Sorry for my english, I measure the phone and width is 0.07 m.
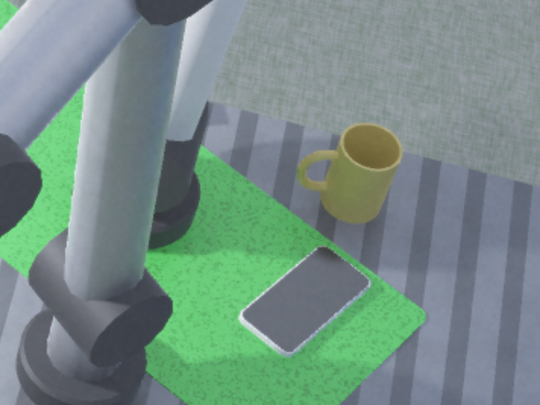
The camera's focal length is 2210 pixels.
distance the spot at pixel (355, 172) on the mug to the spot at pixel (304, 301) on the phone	0.15 m
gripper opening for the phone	0.07 m
